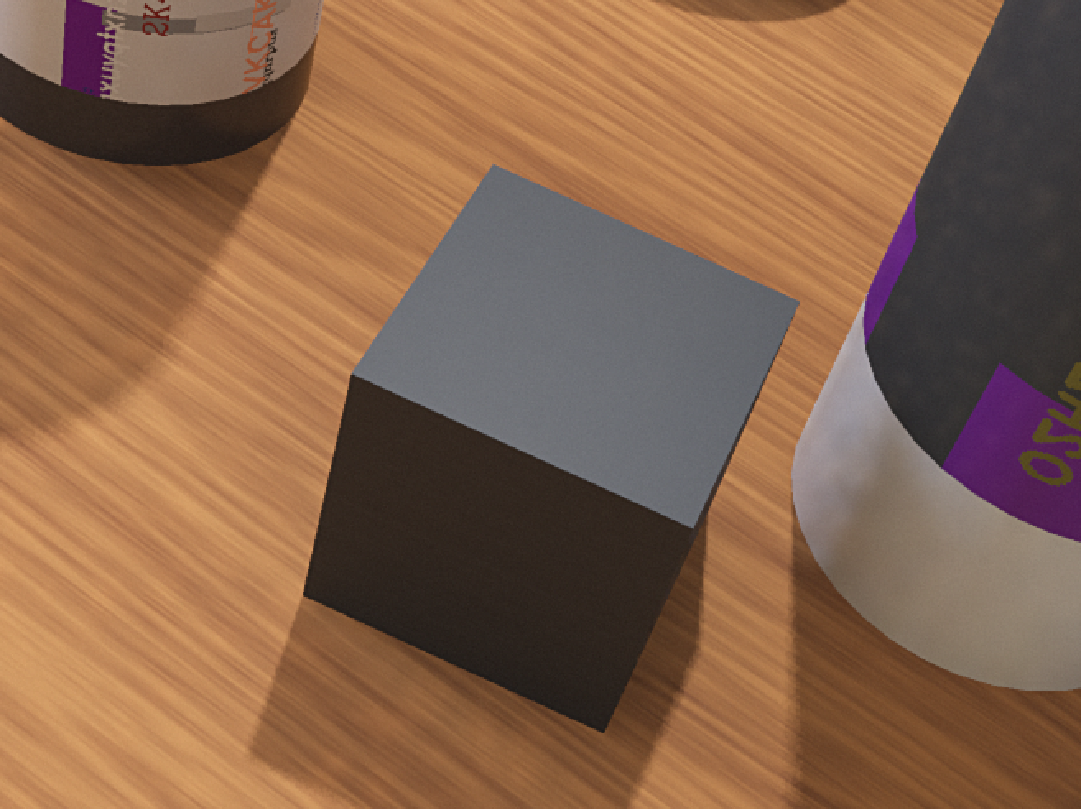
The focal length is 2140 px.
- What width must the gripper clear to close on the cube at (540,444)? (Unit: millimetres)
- about 54 millimeters
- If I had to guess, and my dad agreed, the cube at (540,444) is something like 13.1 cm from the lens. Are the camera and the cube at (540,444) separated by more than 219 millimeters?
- yes
